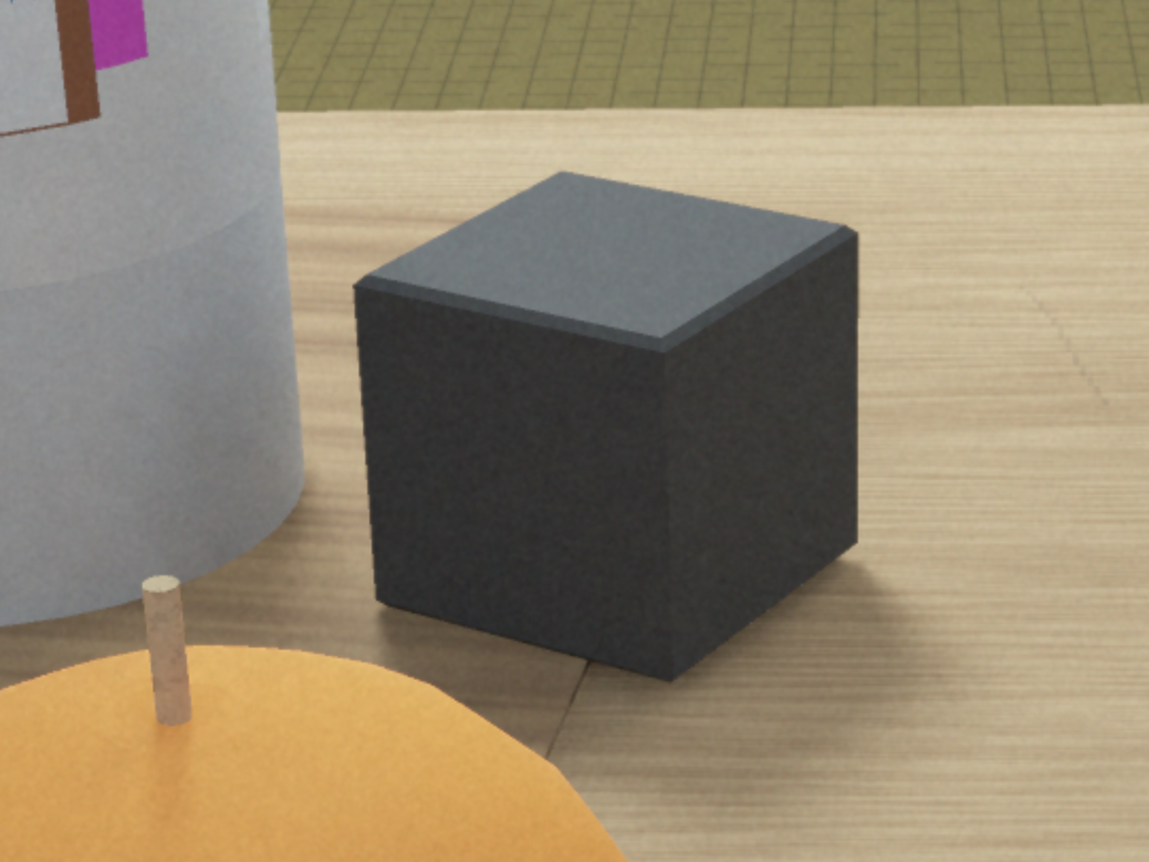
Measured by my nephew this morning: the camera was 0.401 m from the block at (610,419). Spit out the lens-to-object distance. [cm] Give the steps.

Depth = 40.1 cm, as given
Answer: 40.1 cm
